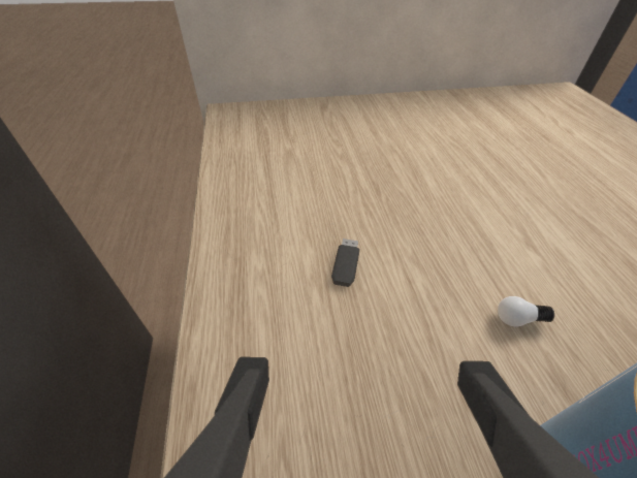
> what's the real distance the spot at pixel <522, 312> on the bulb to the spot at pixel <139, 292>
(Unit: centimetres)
107.3
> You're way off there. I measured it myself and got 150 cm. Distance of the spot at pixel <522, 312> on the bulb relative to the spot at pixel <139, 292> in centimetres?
150
